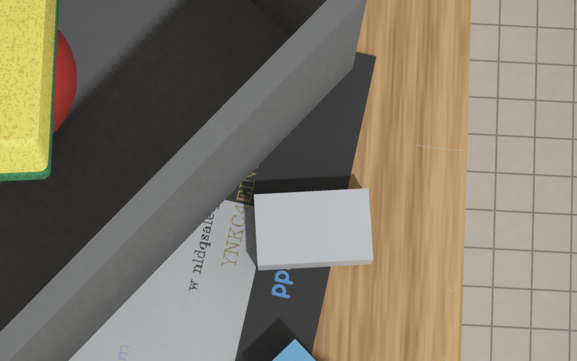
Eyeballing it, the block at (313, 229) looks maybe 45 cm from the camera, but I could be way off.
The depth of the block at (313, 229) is 68 cm.
